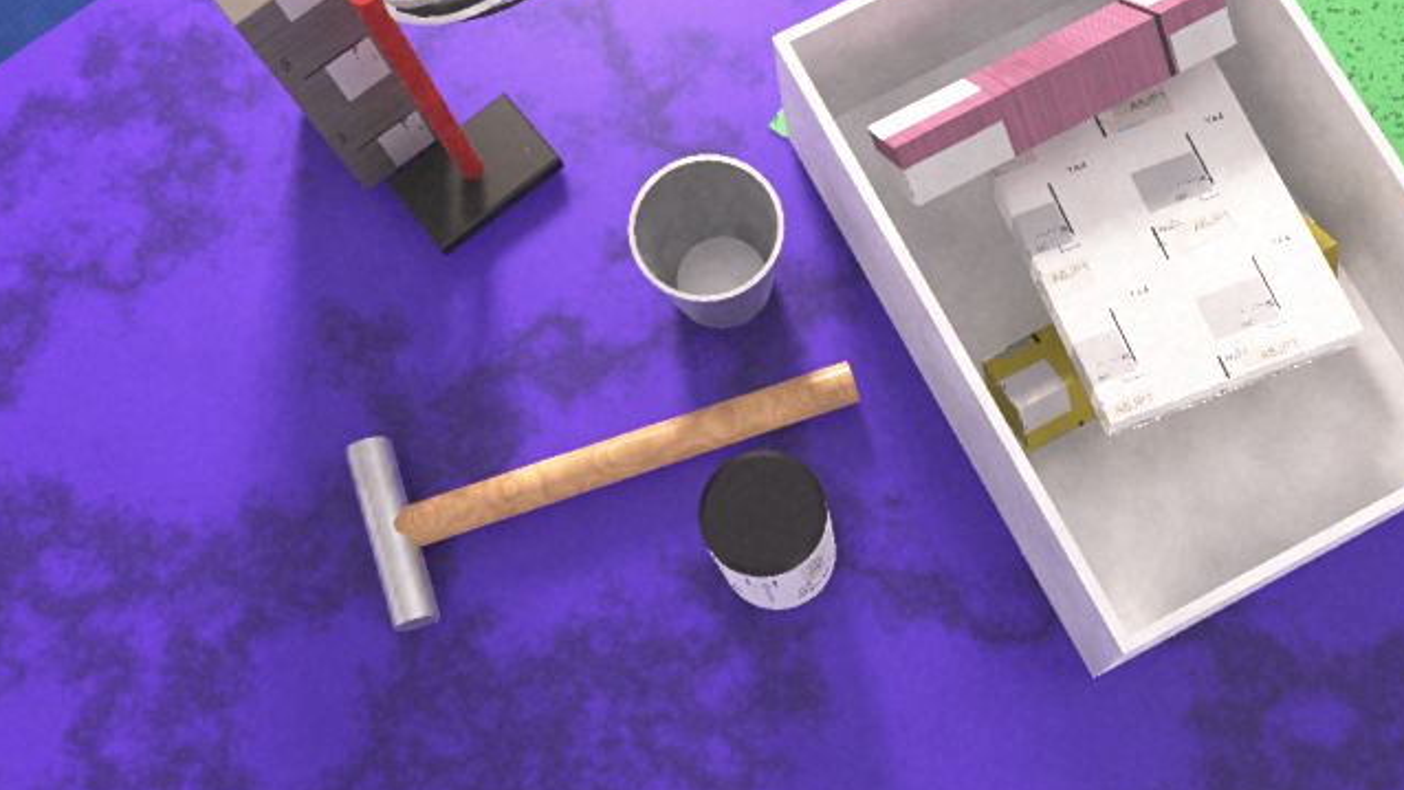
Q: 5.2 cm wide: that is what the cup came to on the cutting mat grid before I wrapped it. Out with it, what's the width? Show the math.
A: True size = 5.2 cm (given)
Answer: 5.2 cm
